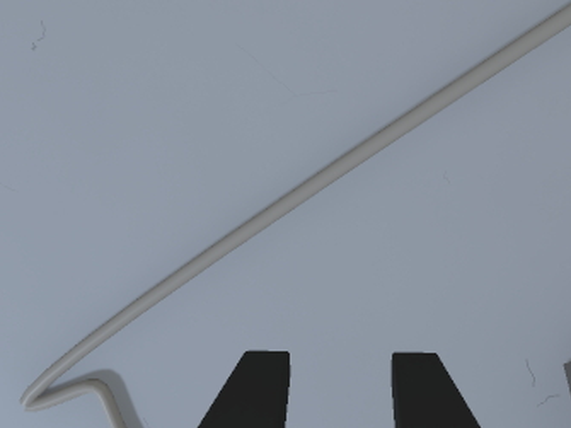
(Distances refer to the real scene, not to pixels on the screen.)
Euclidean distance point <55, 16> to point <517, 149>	4.4 inches
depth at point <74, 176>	7.9 inches
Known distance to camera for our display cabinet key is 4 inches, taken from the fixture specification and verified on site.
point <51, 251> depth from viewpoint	8.3 inches
